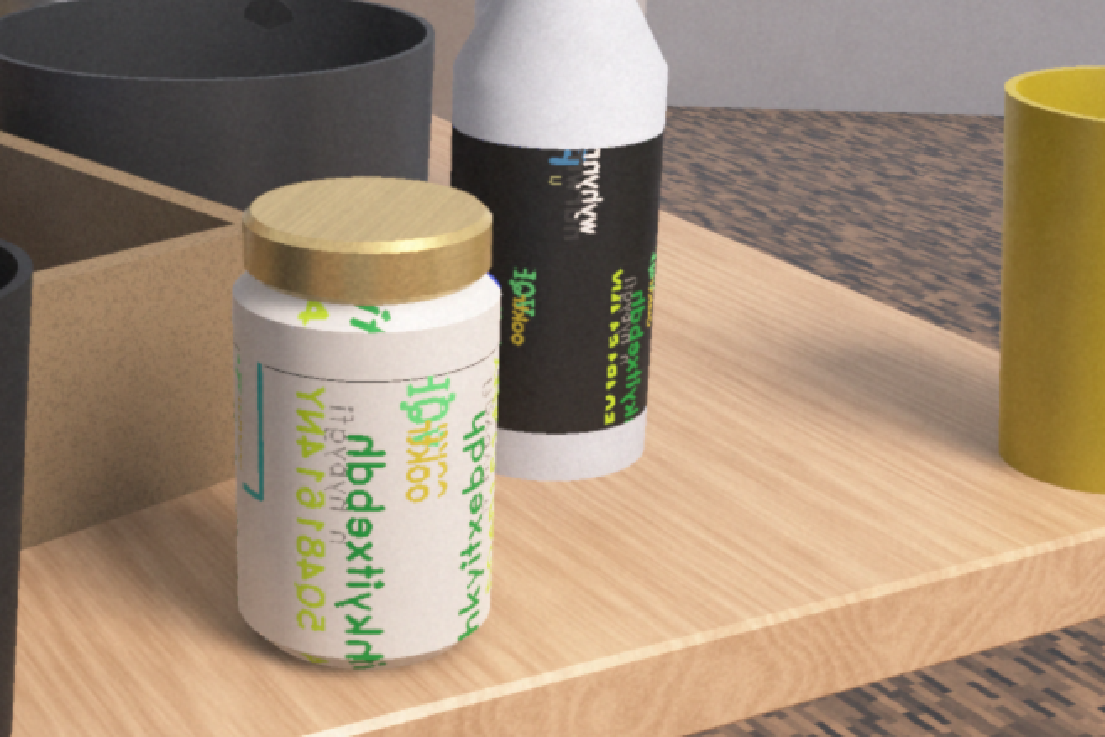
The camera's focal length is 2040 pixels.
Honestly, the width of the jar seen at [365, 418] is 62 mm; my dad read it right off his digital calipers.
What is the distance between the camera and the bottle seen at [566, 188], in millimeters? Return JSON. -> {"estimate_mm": 571}
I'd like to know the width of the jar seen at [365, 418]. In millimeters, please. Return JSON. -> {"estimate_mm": 62}
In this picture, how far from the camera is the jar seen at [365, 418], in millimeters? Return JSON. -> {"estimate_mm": 468}
